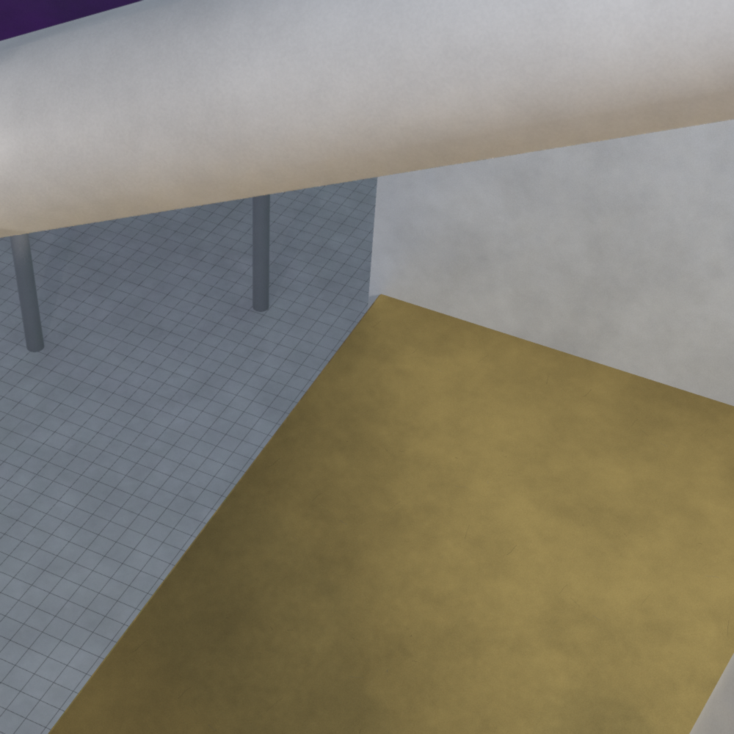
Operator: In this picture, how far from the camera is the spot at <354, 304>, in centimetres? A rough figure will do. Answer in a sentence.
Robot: The distance from the camera to the spot at <354, 304> is 217 centimeters.
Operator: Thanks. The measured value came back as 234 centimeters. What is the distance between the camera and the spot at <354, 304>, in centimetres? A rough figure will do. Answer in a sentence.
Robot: The range from the camera to the spot at <354, 304> is 234 centimeters.
